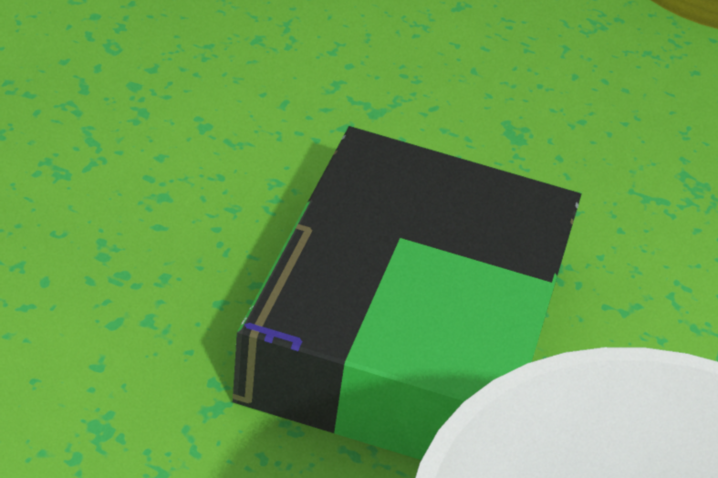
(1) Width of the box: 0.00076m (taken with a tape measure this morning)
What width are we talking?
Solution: That 0.00076m doesn't fit this picture. I'd estimate 0.07m.
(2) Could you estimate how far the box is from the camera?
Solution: 0.343m
